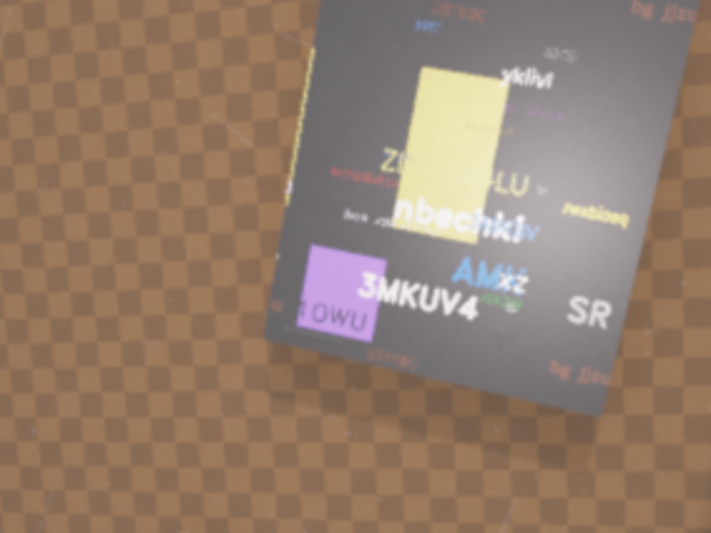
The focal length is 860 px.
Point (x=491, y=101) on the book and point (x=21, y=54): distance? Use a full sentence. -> A straight line from point (x=491, y=101) on the book to point (x=21, y=54) would be 19.6cm long.
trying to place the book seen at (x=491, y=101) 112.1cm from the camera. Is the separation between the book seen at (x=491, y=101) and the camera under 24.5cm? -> no
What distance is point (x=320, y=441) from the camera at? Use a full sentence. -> Along the camera's viewing axis, point (x=320, y=441) is 34.2cm out.
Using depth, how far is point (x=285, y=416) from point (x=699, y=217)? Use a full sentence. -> The distance from point (x=285, y=416) to point (x=699, y=217) is 17.4cm.
